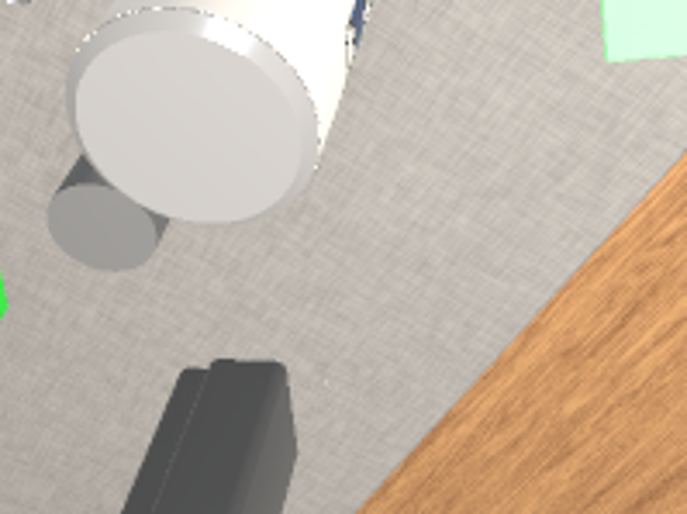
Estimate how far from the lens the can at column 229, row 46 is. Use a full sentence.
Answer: Measured from the camera, the can at column 229, row 46 is 11.2in away.
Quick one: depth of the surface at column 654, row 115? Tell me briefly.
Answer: The depth of the surface at column 654, row 115 is 16.1in.
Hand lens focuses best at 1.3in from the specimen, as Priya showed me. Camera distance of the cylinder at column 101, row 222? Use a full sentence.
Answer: Seen from the camera, the cylinder at column 101, row 222 lies at a depth of 17.1in.
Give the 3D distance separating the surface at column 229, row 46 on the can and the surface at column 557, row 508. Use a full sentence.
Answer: A straight line from the surface at column 229, row 46 on the can to the surface at column 557, row 508 would be 66.5in long.
